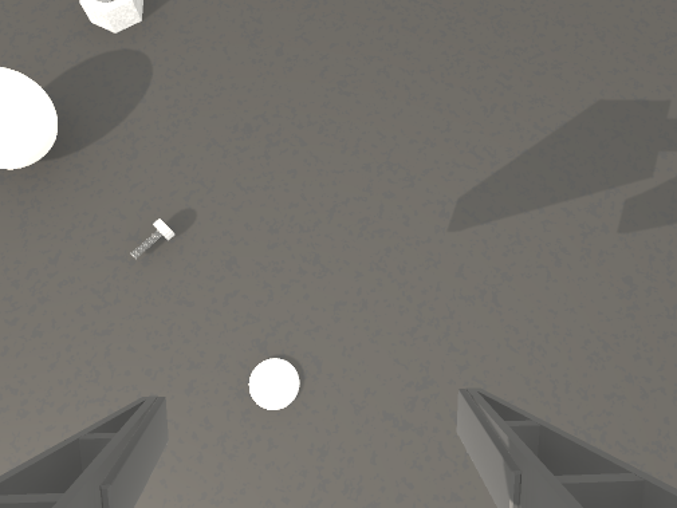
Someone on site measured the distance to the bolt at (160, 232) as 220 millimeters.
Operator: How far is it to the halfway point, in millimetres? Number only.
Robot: 110
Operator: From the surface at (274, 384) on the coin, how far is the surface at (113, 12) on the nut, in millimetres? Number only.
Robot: 196
